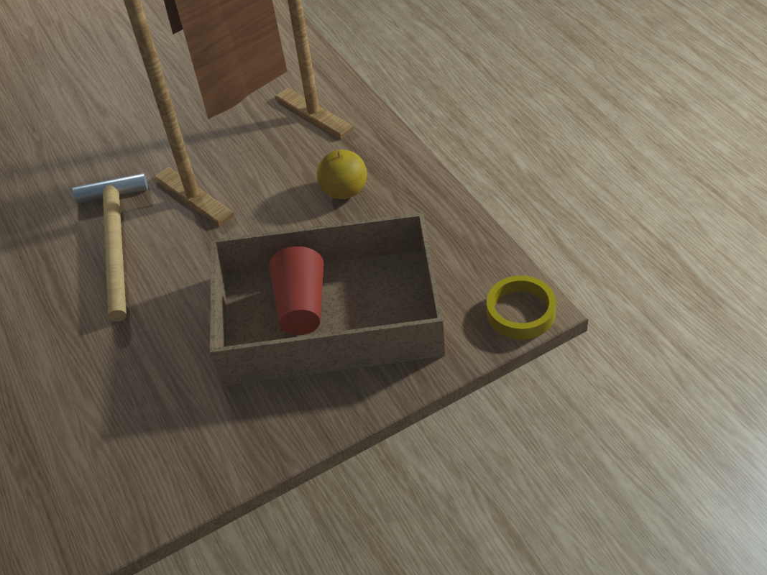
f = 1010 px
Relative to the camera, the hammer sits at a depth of 5 ft.
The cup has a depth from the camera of 4 ft.
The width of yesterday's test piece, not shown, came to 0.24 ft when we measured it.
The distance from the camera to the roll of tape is 5 ft.
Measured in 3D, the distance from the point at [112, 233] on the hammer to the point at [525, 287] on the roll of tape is 2 ft.
